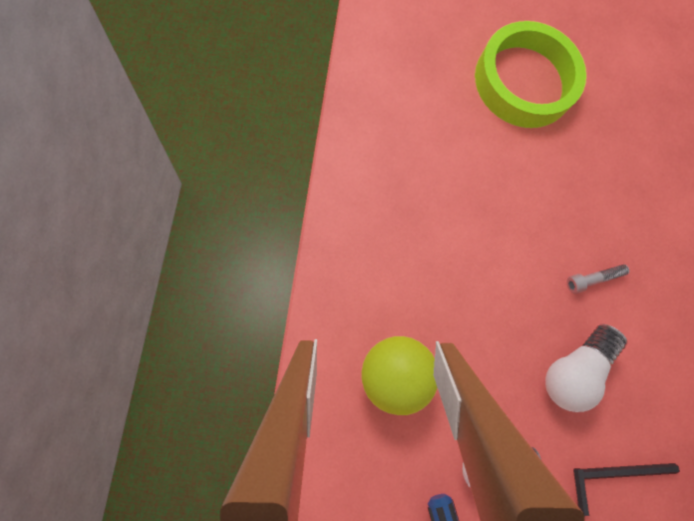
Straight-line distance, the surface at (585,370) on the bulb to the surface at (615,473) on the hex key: 90 millimeters.
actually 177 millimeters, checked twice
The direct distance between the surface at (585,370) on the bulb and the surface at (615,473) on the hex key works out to 177 millimeters.
